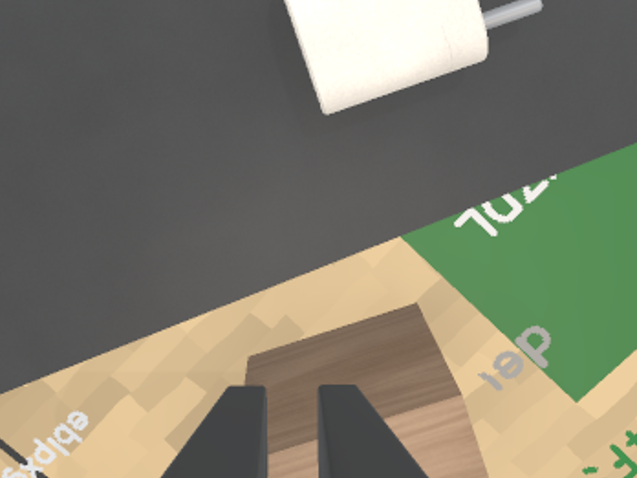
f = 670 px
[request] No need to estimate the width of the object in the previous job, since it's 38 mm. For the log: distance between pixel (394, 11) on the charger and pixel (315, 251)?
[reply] Around 72 mm.
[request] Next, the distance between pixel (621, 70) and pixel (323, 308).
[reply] Around 107 mm.
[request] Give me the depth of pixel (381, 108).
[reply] Around 183 mm.
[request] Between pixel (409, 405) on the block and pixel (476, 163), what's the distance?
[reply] Around 72 mm.
